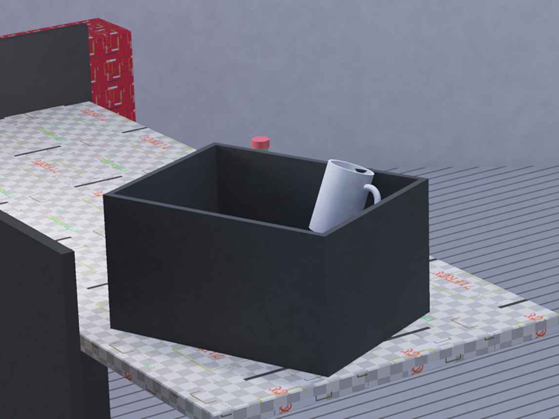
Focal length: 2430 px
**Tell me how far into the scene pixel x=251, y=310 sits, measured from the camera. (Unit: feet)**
Approximately 11.8 feet.

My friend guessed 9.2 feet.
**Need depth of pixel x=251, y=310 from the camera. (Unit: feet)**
Approximately 11.8 feet.

